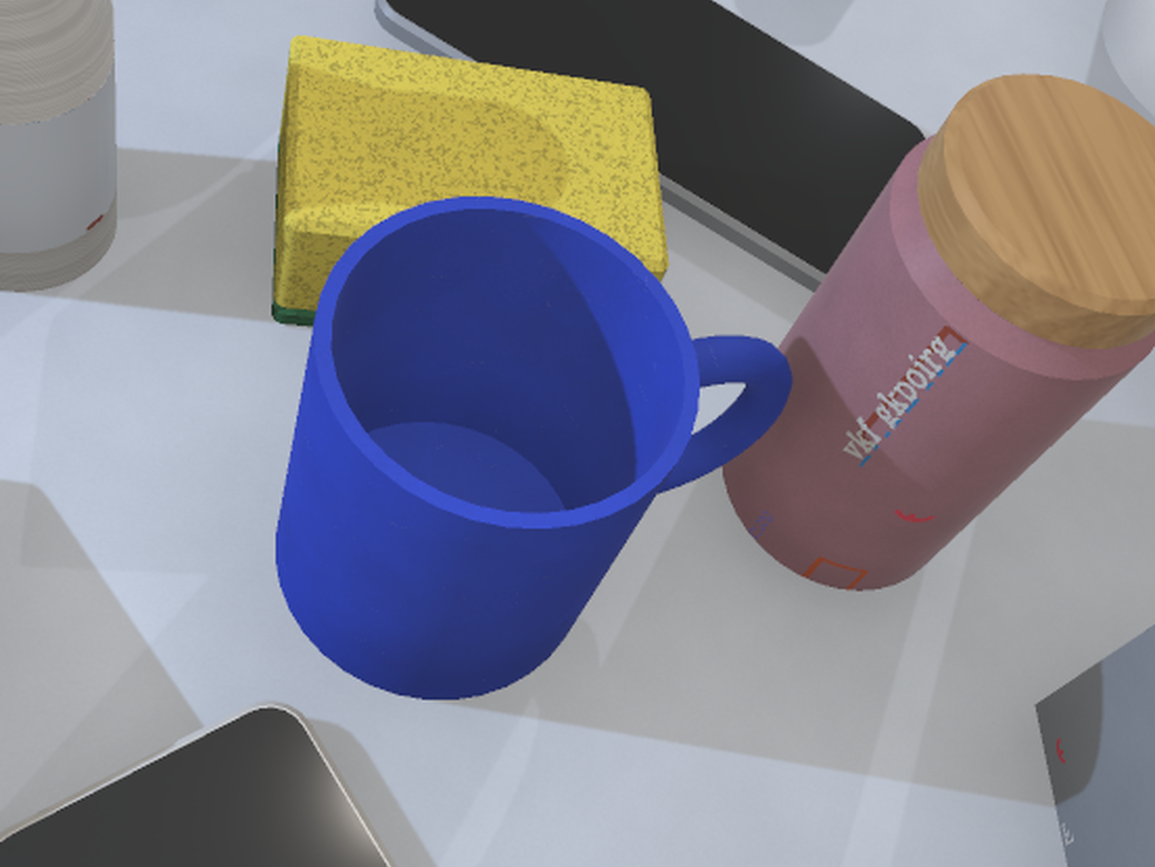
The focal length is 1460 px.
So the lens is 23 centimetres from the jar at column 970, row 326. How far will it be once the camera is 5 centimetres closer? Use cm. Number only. 18
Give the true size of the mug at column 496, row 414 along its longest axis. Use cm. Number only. 8.9
